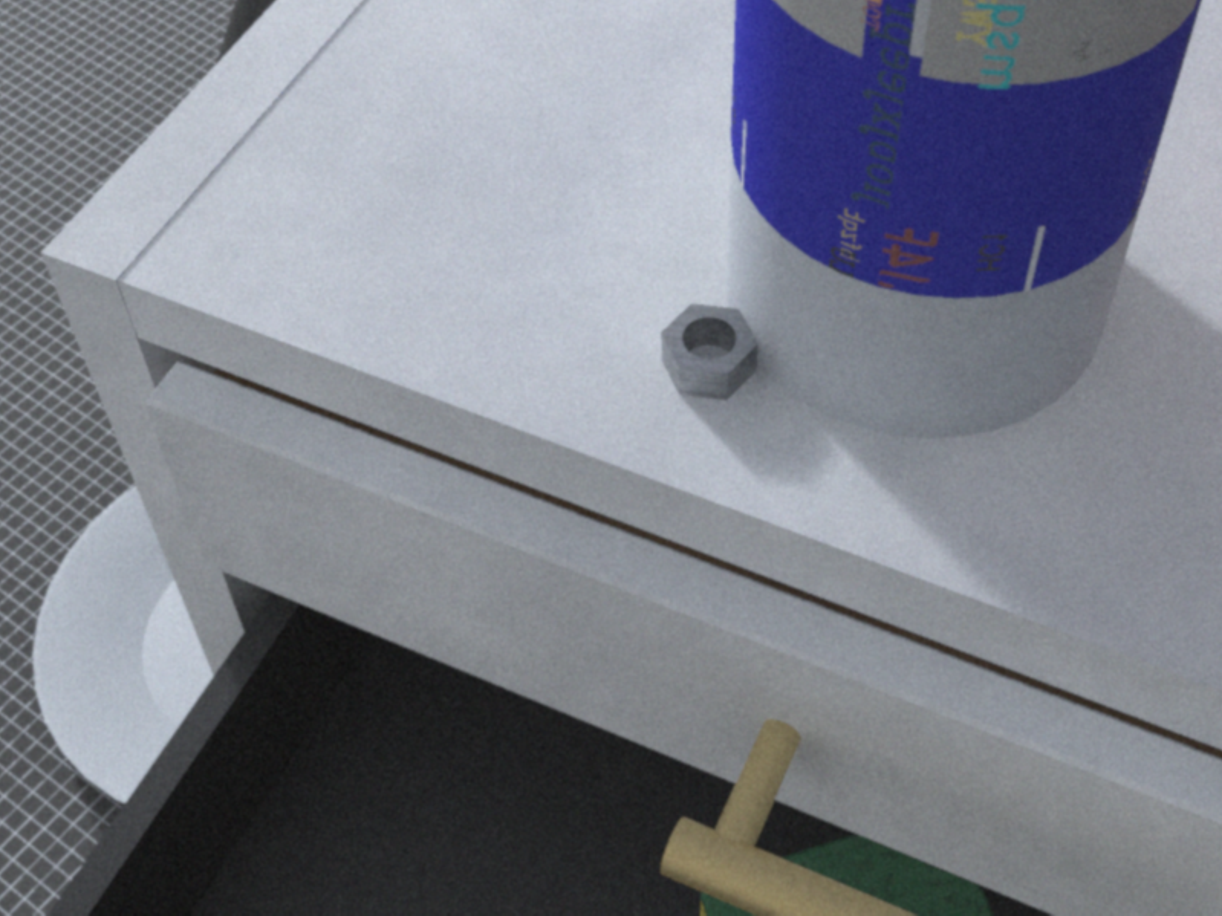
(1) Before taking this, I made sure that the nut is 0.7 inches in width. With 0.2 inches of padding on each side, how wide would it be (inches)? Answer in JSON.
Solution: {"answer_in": 1.1}
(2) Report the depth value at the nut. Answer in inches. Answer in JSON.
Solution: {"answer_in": 13.2}
